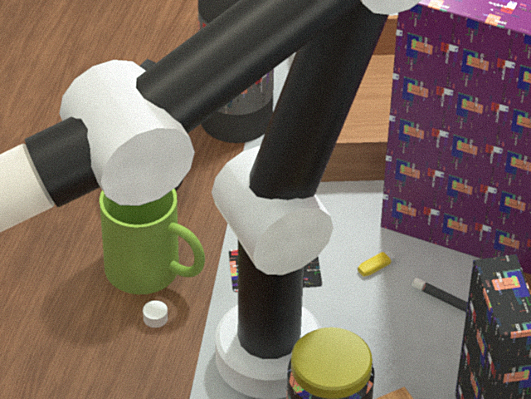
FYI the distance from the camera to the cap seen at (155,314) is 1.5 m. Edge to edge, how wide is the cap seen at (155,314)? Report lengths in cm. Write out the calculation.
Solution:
Depth: about 150.0 cm, as given
Edges: (143, 314), (167, 314)
Apparent size = 167 - 143 = 24 px
Focal length: about 1880 px
Physical size = depth * apparent size / focal length = 150.0 * 24 / 1880 = 1.9 cm
